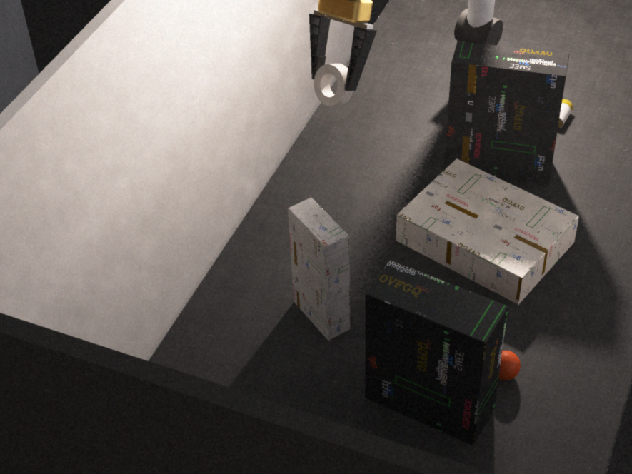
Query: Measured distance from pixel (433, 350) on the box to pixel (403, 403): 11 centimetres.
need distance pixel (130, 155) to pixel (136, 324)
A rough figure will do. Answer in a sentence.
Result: A string stretched from pixel (130, 155) to pixel (136, 324) would measure 29 centimetres.
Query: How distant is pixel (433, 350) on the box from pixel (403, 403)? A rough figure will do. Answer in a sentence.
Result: Going straight from pixel (433, 350) on the box to pixel (403, 403) covers 11 centimetres.
